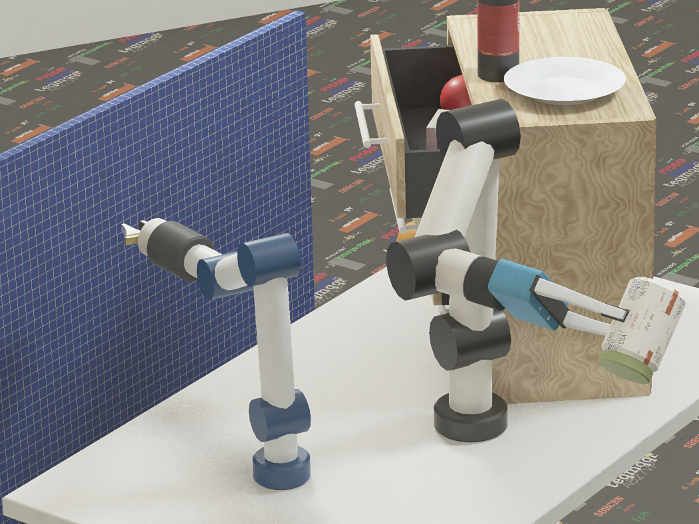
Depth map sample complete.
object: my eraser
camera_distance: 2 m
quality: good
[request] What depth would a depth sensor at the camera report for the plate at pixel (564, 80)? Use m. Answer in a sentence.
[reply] It's roughly 4.57 m from the lens.
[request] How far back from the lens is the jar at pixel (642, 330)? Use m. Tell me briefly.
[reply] 4.02 m, roughly.
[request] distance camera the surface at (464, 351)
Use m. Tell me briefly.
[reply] Maybe 4.43 m.
